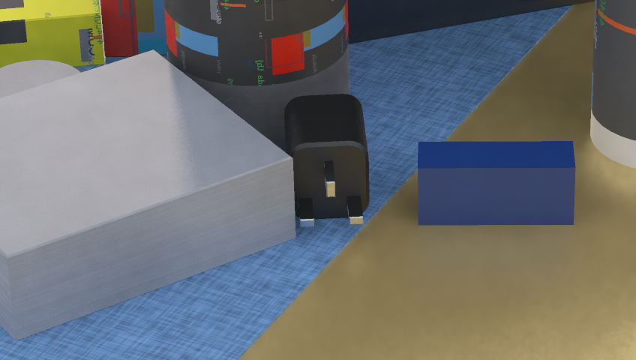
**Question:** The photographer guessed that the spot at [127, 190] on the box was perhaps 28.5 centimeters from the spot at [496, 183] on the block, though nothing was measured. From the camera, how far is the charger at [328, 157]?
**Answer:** 108.5 centimeters from the camera.

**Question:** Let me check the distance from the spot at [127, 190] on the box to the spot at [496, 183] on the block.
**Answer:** Close to 16.7 centimeters.

